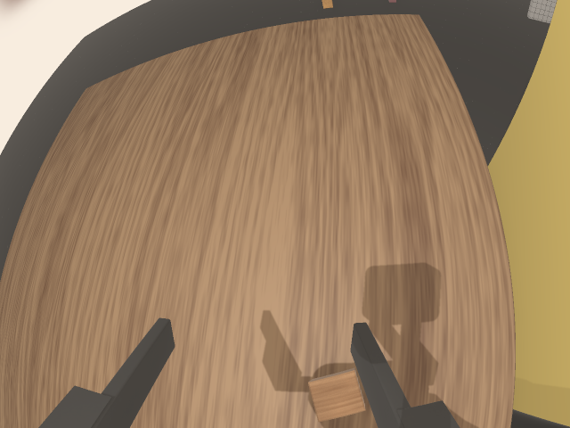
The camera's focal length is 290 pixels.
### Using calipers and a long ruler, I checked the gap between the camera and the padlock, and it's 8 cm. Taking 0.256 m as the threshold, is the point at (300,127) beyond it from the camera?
Yes

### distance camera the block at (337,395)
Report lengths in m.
0.202

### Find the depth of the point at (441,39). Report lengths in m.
1.267

